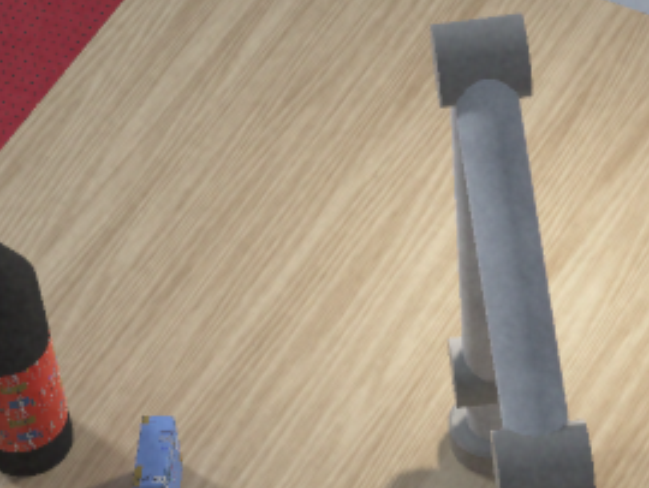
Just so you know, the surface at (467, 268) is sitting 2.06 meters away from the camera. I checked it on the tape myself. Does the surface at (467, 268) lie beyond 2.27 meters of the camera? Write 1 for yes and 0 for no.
0

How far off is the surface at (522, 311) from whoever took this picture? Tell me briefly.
Depth: 1.83 meters.

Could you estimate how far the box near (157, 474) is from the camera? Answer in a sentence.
The camera is 2.2 meters from the box near (157, 474).

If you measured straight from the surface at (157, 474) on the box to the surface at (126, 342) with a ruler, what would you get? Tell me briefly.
0.18 meters

